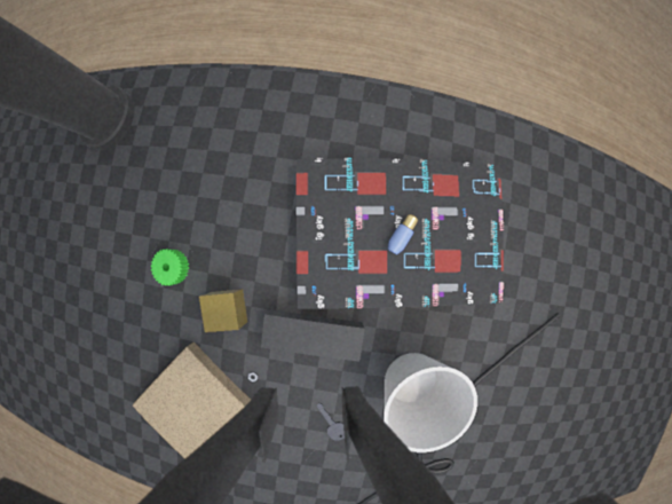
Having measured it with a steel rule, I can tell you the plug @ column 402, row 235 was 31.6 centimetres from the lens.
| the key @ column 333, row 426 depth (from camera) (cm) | 35.6 |
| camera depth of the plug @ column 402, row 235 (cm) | 31.6 |
